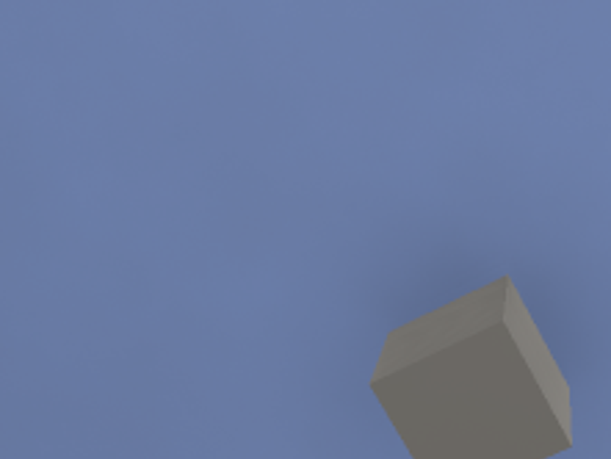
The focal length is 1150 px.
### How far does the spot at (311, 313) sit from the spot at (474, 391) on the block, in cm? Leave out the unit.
5.4

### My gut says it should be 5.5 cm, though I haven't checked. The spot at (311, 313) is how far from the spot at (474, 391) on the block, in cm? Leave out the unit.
5.4

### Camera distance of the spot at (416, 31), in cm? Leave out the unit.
25.9

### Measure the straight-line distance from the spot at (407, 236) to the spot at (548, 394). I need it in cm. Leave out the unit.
5.2

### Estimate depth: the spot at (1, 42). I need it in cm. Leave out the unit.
28

